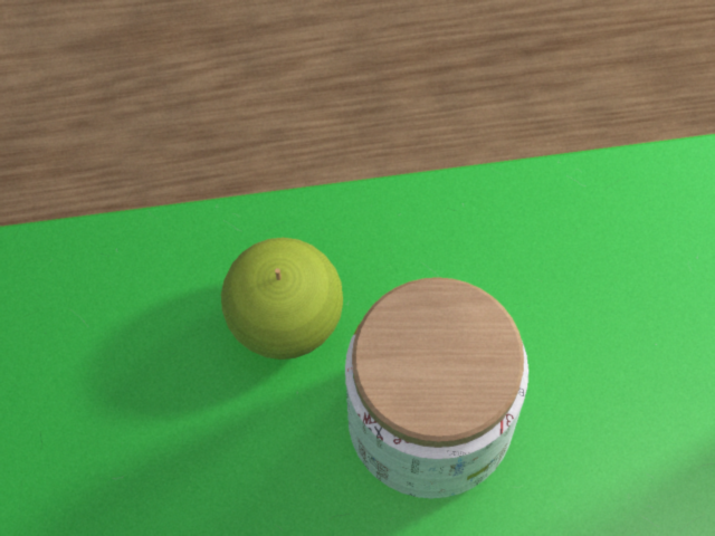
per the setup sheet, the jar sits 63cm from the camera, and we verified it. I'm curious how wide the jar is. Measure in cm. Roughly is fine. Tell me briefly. 8cm wide.
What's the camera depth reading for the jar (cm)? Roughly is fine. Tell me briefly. According to the information above, 63cm.
